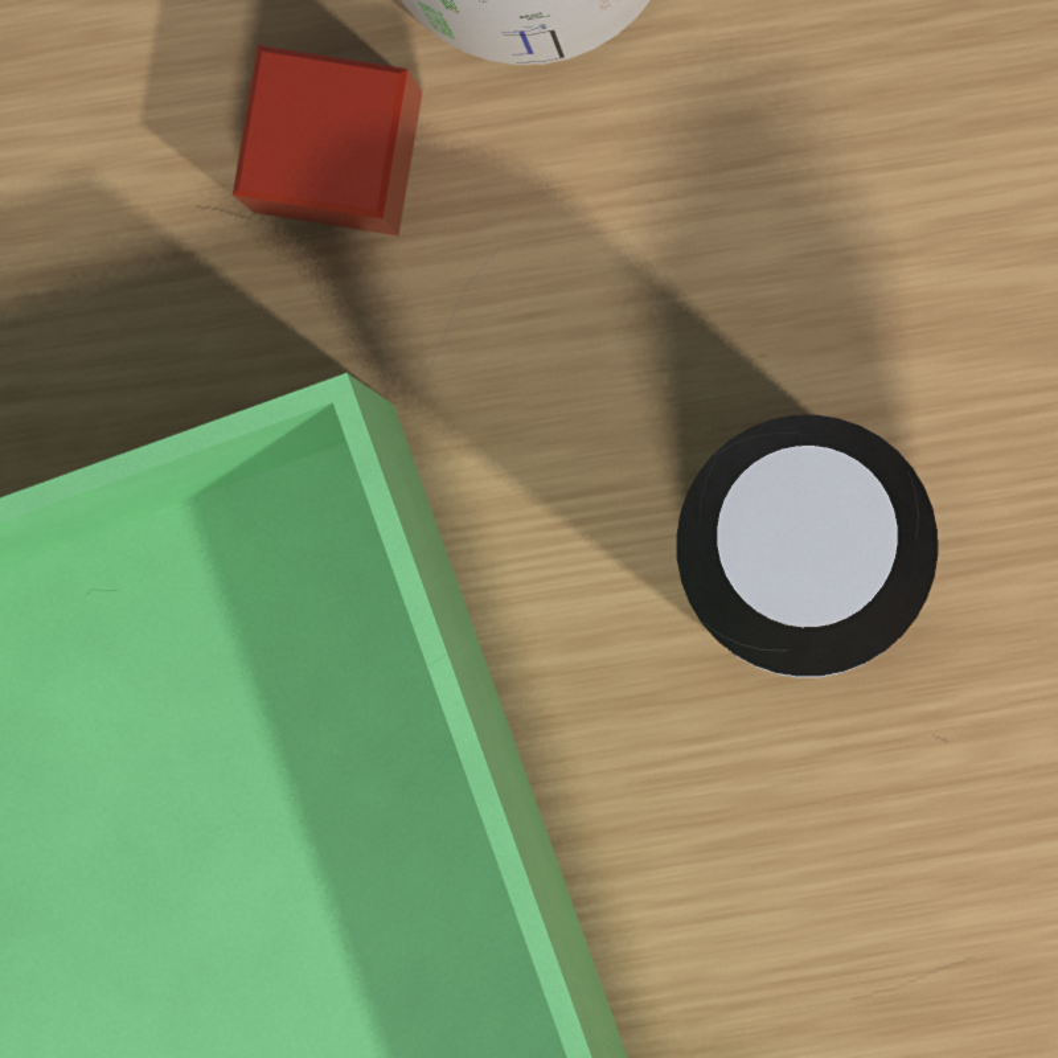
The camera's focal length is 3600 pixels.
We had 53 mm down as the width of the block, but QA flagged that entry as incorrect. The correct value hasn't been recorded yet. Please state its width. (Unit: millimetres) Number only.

34

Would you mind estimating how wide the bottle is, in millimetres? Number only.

46

